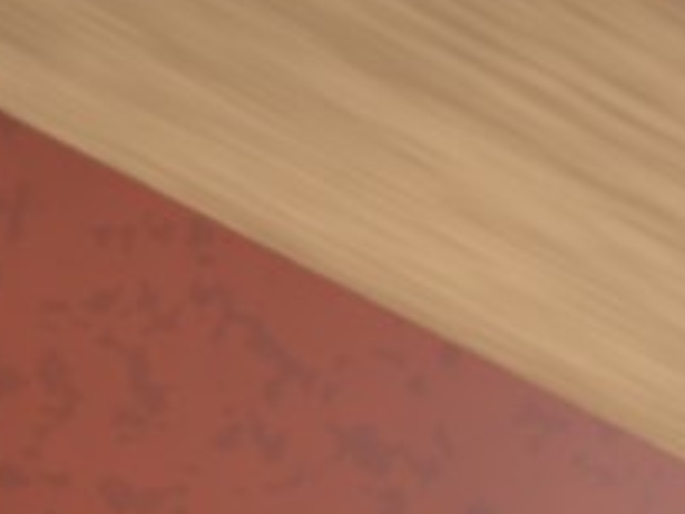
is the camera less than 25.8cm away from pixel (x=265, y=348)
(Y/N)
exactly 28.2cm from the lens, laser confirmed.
N.
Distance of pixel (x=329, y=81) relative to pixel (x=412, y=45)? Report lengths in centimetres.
1.6
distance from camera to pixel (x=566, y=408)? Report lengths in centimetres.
27.9
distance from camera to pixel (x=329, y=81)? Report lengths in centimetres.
26.6
